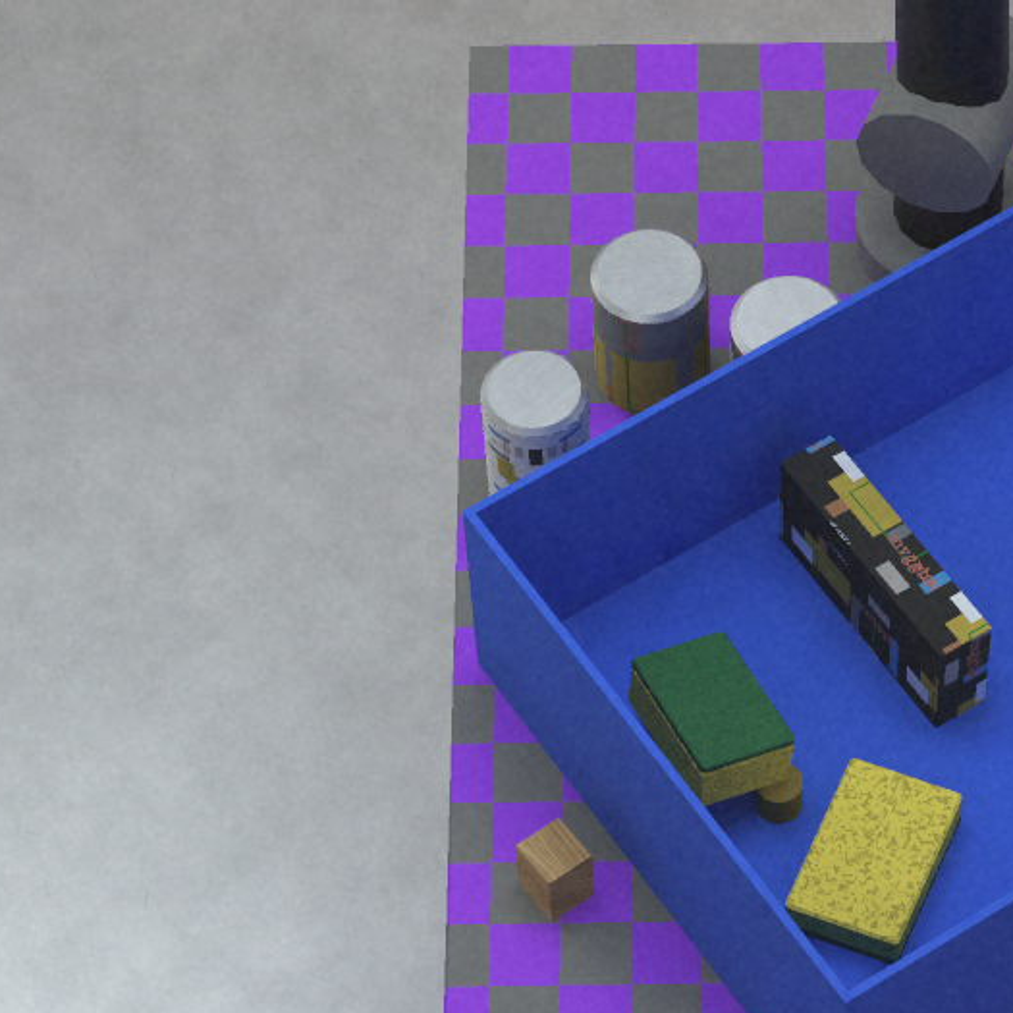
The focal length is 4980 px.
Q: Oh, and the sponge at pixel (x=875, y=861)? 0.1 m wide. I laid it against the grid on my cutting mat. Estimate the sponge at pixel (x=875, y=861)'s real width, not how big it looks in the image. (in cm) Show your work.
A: Real size = 10.0 cm (given)
No estimate is needed, so the answer is 10.0 cm.
